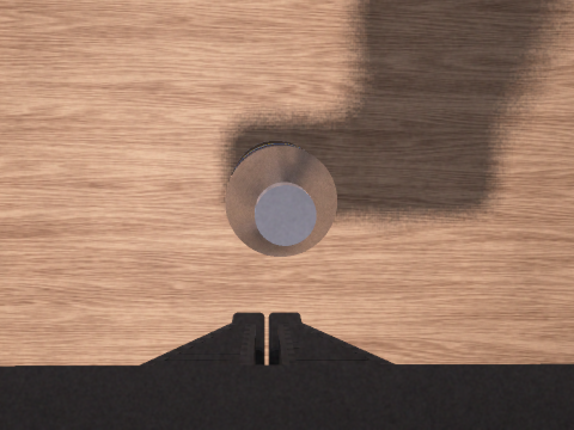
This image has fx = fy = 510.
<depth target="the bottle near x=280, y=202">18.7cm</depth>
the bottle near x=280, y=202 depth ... 18.7cm
